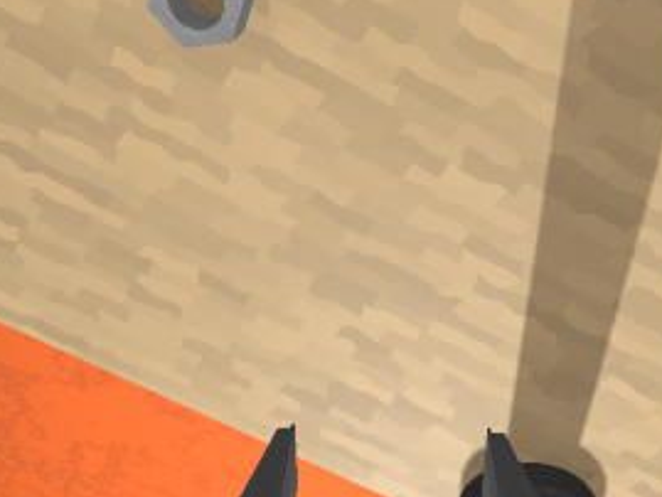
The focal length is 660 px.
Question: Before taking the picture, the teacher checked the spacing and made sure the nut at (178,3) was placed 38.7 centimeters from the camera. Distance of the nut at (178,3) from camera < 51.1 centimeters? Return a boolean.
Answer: True

